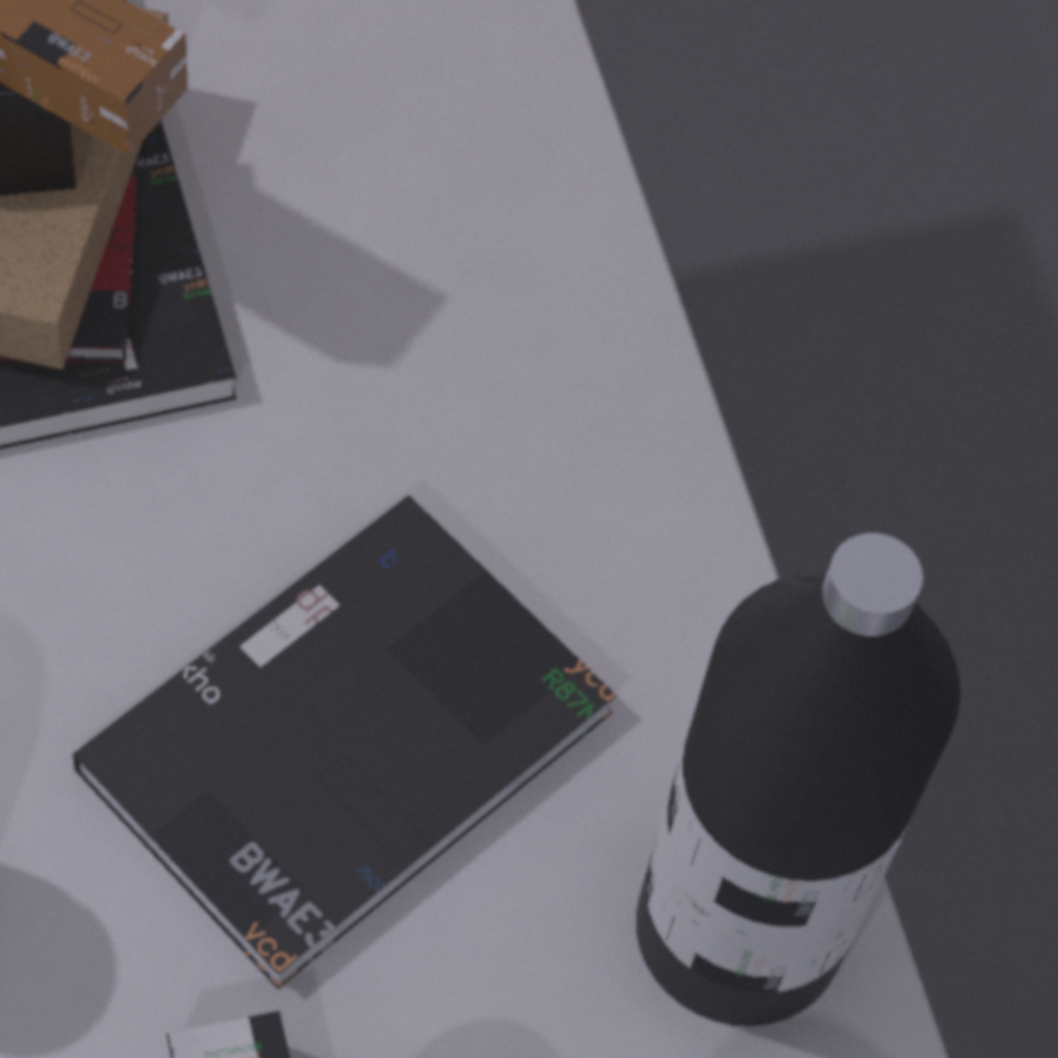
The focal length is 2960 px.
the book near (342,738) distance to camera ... 1.269 m
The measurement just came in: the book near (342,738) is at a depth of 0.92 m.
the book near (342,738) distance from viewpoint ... 0.92 m
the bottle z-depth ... 0.742 m
